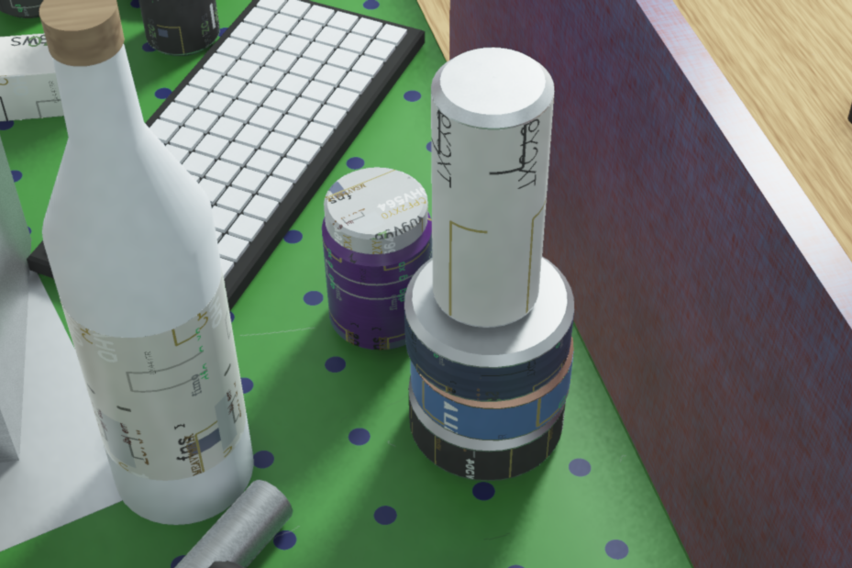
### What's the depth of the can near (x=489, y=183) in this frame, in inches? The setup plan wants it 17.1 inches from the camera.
Roughly 24.8 inches.

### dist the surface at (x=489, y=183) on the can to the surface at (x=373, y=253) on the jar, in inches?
Roughly 6.1 inches.

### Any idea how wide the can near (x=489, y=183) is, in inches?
Roughly 2 inches.

